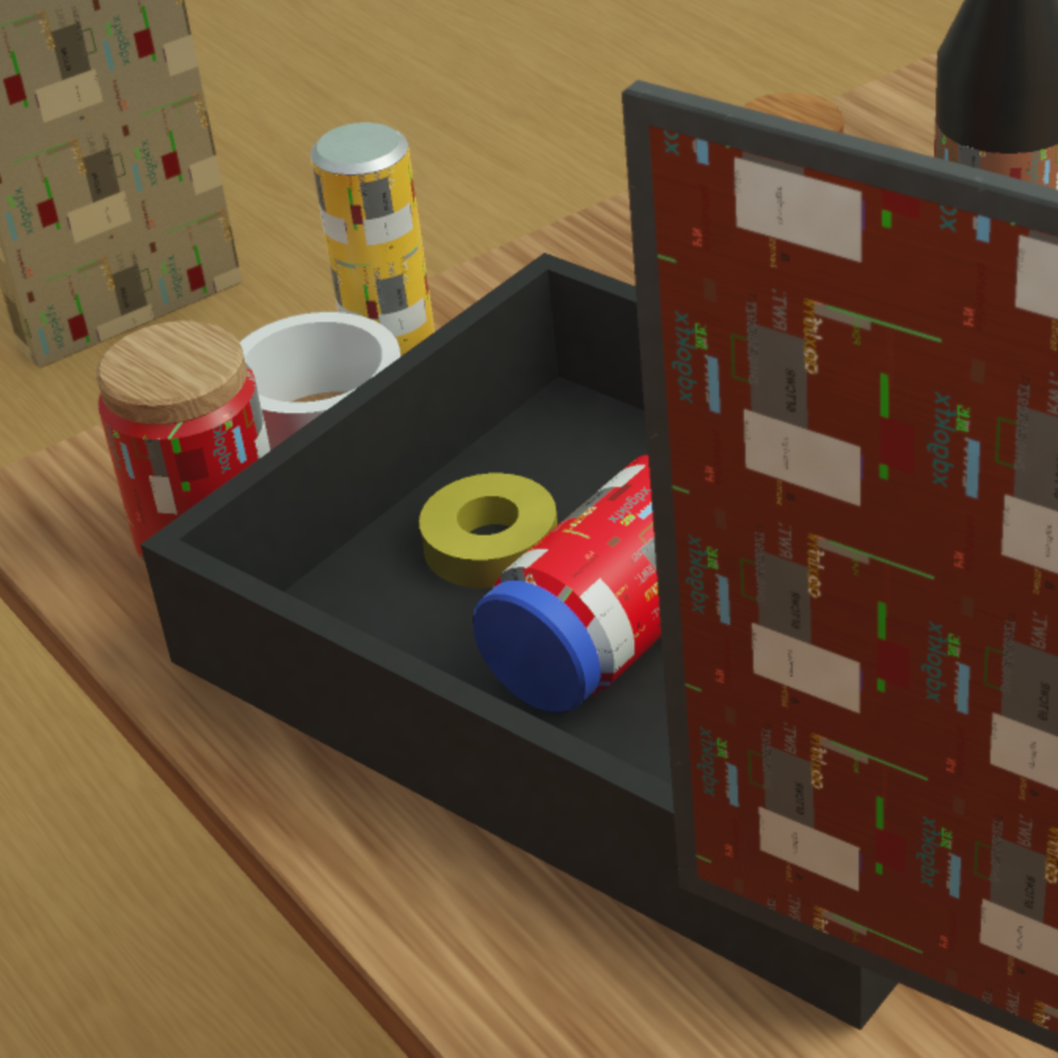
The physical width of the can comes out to 5.2 cm.
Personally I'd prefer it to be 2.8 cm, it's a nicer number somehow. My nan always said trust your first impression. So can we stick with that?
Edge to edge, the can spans 5.2 cm.
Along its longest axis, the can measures 11.6 cm.
